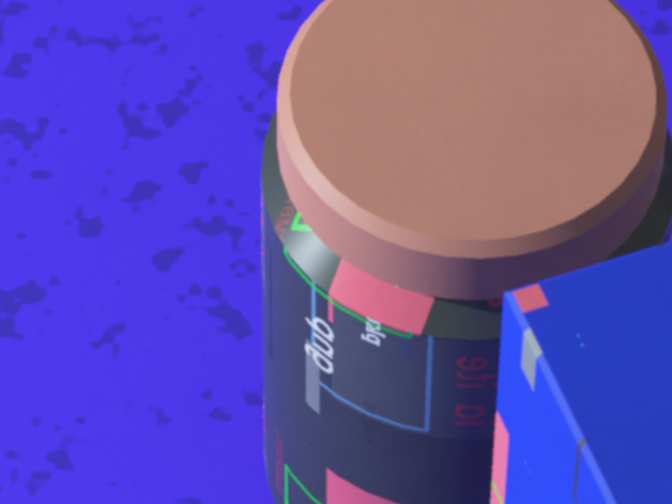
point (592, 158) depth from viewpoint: 0.698 m
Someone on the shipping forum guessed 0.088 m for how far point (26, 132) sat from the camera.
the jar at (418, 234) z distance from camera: 0.689 m
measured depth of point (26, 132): 0.836 m
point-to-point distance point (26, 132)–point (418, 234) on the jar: 0.164 m
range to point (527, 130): 0.701 m
